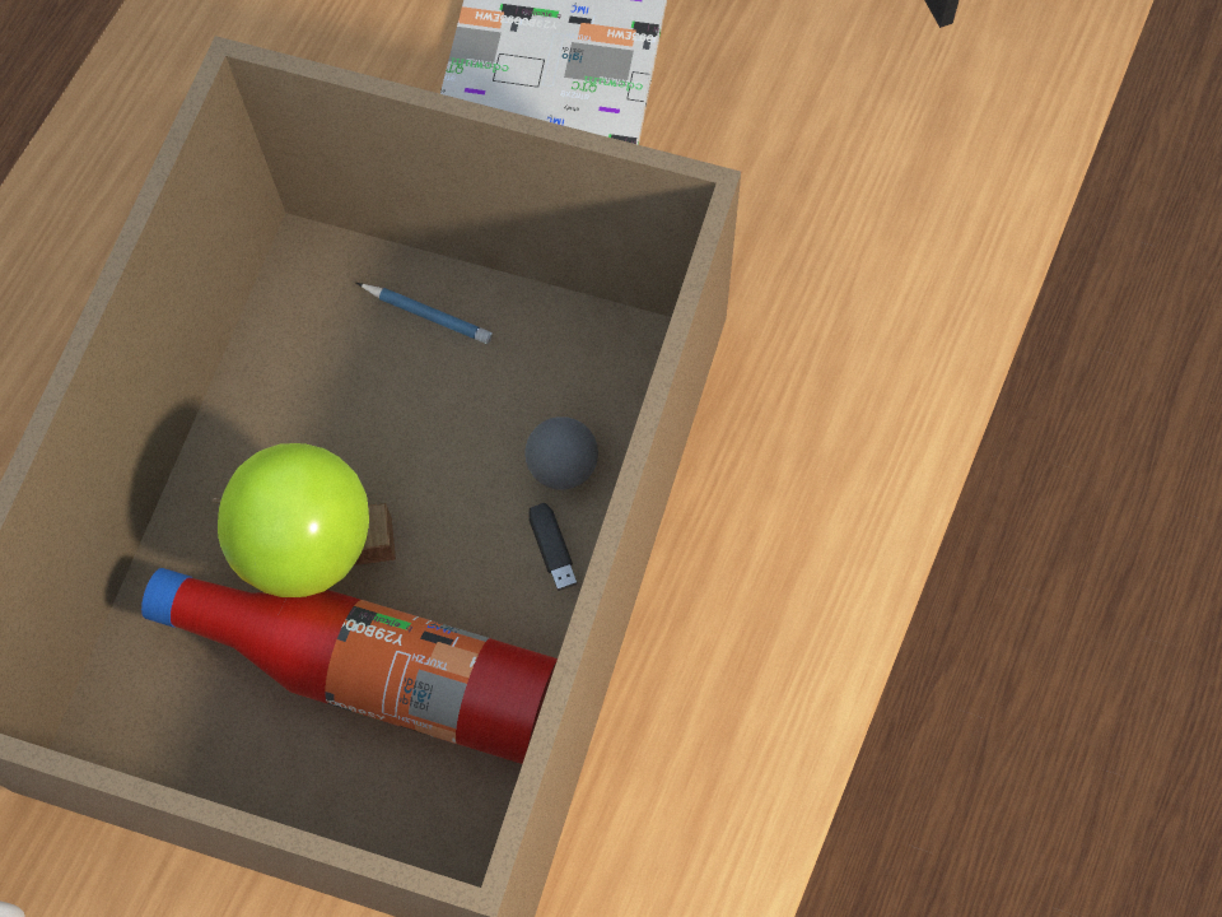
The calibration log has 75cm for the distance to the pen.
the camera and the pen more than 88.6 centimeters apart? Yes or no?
no
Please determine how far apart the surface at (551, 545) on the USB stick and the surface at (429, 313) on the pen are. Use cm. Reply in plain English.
It comes to 12.4 centimeters.
